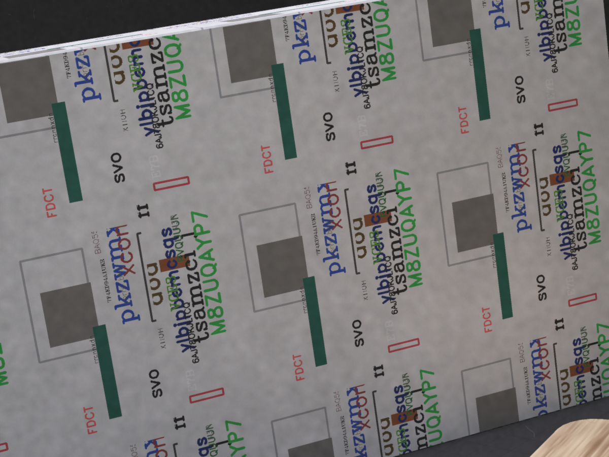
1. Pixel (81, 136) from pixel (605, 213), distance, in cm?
22.7 cm.
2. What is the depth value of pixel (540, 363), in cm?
56.4 cm.
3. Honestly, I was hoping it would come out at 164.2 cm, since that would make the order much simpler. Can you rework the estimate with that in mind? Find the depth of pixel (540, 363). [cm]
56.4 cm.
